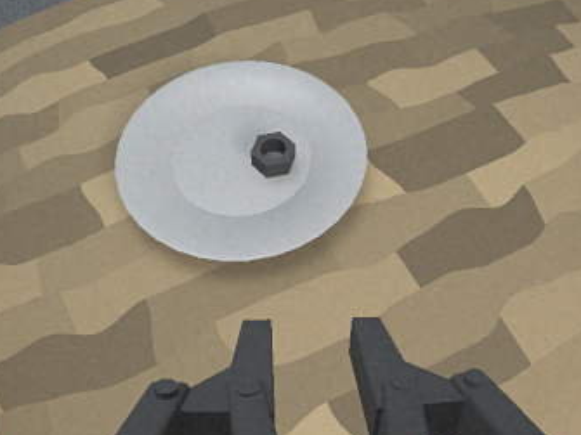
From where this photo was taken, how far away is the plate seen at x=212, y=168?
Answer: 33.5 centimetres.
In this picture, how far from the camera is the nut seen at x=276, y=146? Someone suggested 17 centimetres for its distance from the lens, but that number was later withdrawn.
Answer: 33.8 centimetres.
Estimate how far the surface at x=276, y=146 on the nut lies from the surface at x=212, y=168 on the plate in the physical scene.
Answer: 4.5 centimetres.
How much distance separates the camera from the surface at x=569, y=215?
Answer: 32.4 centimetres.
